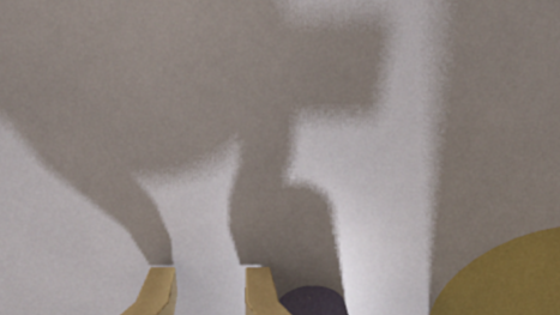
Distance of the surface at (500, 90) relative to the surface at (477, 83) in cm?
Somewhere around 0.8 centimetres.
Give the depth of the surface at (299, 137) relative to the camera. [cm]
It's 13.8 centimetres away.
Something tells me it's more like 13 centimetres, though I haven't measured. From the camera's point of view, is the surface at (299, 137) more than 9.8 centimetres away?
Yes.
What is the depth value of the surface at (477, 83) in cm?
Around 13.4 centimetres.
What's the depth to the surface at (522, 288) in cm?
The depth is 15 centimetres.
